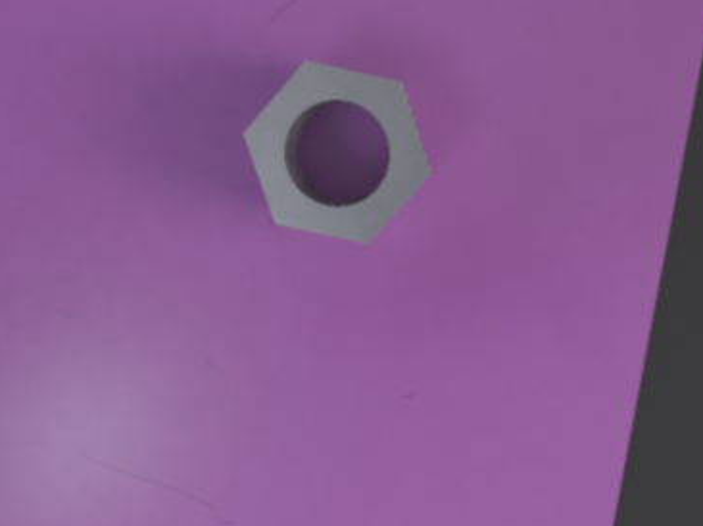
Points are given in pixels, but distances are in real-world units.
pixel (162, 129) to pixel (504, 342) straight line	8.8 centimeters
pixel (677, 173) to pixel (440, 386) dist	7 centimeters
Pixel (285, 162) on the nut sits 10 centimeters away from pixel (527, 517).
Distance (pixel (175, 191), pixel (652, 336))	11.1 centimeters
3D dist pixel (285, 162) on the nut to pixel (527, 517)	10 centimeters
